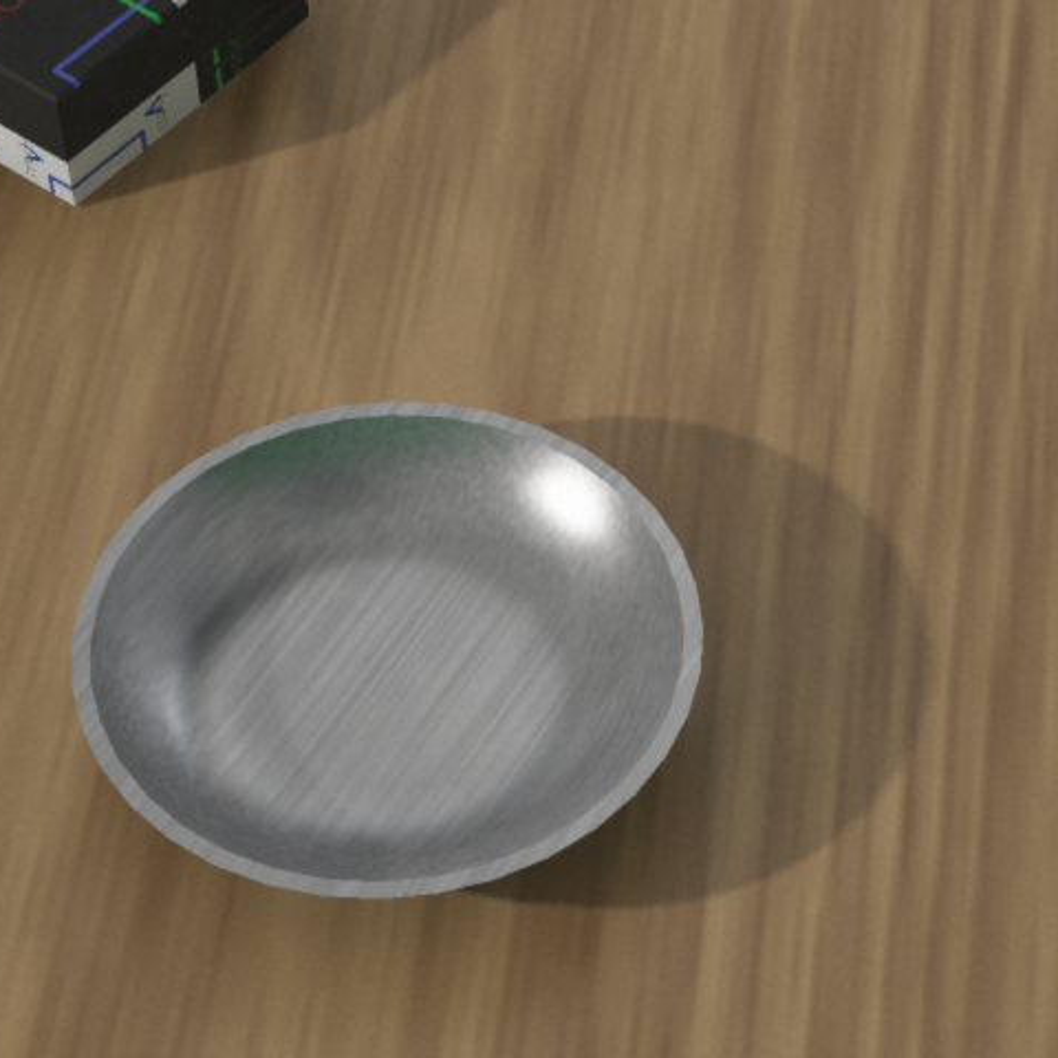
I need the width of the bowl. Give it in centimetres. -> 9.9cm
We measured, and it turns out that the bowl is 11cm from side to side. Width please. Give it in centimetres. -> 11cm
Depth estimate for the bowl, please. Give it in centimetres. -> 61.5cm
